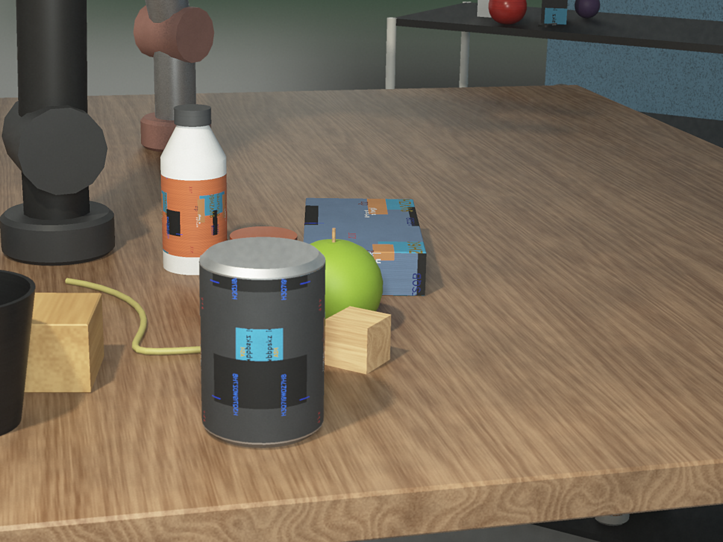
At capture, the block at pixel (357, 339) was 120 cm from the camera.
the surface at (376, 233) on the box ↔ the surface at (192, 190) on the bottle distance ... 20.4 cm.
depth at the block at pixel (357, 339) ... 120 cm.
